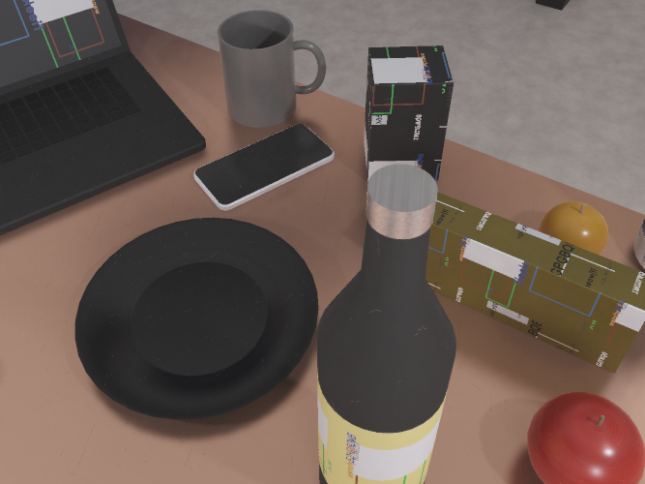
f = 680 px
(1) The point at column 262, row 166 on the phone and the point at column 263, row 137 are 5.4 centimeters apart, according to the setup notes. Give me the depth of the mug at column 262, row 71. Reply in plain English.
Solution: The depth of the mug at column 262, row 71 is 68.1 centimeters.
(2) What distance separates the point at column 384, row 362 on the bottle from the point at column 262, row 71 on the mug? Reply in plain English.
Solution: Straight-line distance, the point at column 384, row 362 on the bottle to the point at column 262, row 71 on the mug: 43.6 centimeters.
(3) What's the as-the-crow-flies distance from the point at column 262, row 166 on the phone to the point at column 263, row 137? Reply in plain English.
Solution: The direct distance between the point at column 262, row 166 on the phone and the point at column 263, row 137 works out to 5.4 centimeters.
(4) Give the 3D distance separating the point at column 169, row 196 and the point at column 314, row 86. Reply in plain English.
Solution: The segment joining the point at column 169, row 196 and the point at column 314, row 86 has a length of 20.2 centimeters.
